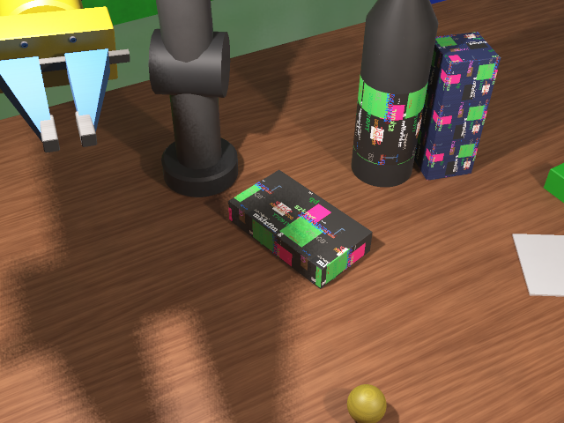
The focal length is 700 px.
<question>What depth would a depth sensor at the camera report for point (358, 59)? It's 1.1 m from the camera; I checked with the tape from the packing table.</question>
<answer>1.1 m.</answer>
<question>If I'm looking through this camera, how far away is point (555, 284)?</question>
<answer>0.76 m.</answer>
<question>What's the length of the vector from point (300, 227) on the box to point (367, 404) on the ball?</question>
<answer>0.228 m.</answer>
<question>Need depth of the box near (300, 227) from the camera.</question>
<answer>0.778 m.</answer>
